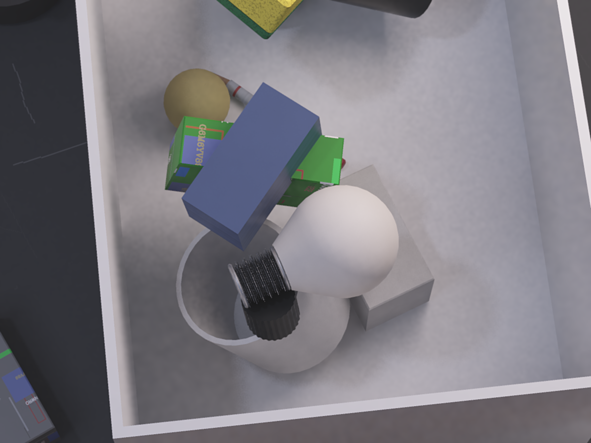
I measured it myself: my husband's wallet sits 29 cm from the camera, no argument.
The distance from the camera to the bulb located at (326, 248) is 103.6 cm.
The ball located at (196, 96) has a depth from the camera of 119.9 cm.
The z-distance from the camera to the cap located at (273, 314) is 106.5 cm.
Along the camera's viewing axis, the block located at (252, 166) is 106.4 cm out.
